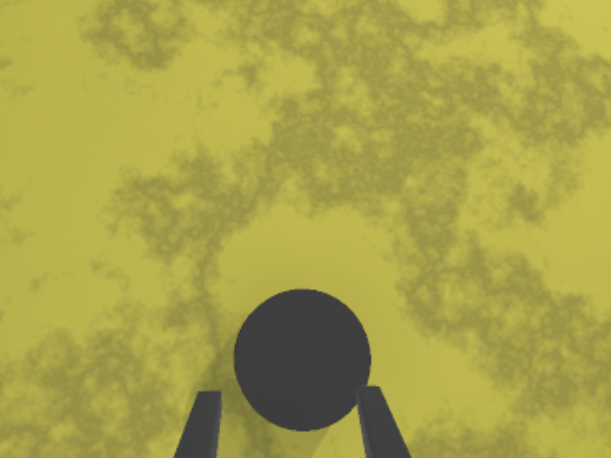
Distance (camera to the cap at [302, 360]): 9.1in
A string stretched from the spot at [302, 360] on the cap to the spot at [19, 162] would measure 5.8in.
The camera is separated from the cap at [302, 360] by 9.1in.
